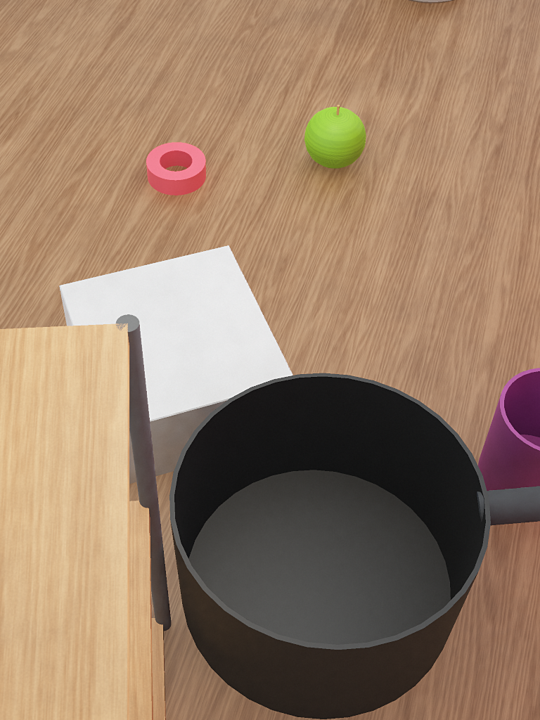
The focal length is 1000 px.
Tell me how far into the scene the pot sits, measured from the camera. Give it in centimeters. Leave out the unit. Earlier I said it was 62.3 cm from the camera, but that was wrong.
73.1
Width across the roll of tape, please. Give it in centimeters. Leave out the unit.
5.7
